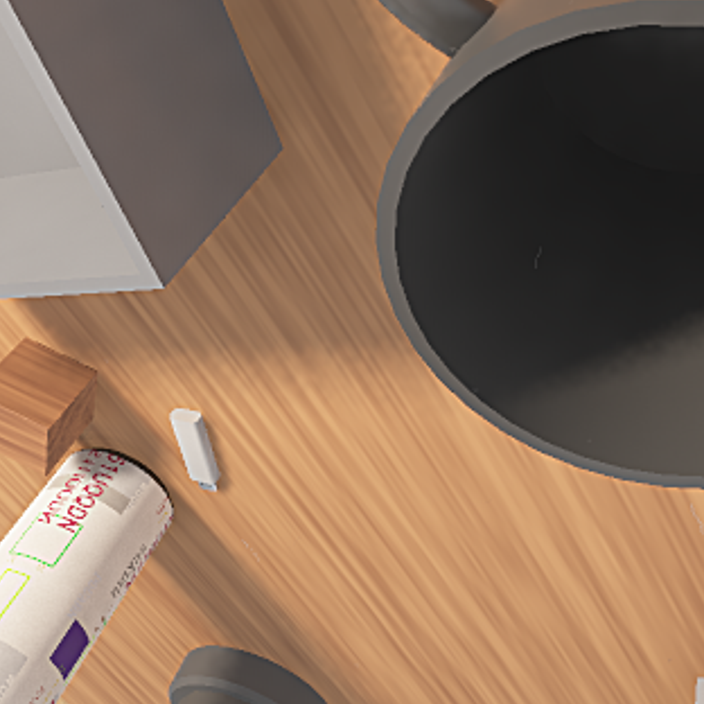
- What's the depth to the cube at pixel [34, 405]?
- 347 millimeters
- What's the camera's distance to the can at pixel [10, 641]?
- 336 millimeters
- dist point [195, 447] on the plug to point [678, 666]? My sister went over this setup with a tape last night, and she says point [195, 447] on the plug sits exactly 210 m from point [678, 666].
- That 210 m doesn't fit this picture. I'd estimate 210 millimeters.
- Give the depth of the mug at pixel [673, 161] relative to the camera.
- 210 millimeters
